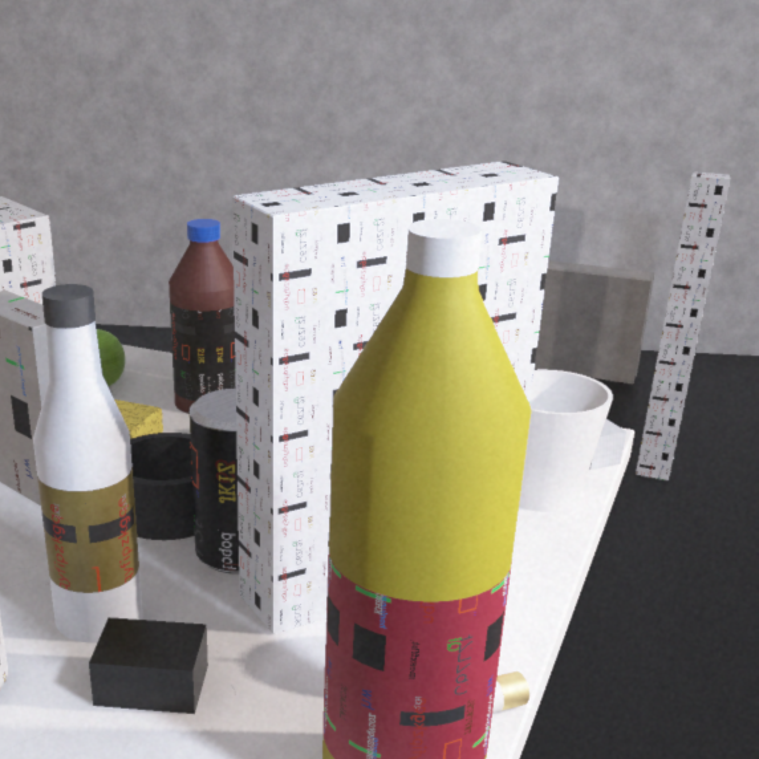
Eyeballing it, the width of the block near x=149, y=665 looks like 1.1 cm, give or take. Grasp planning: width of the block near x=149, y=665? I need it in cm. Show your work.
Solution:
Distance from the camera ≈ 66.0 cm
Opposite edges: (90, 660), (206, 669)
Span in pixels = √((206 - 90)² + (669 - 660)²) = 116 px
Focal length ≈ 1090 px
Actual span = distance from the camera × span in pixels / focal length = 66.0 × 116 / 1090 = 7.0 cm
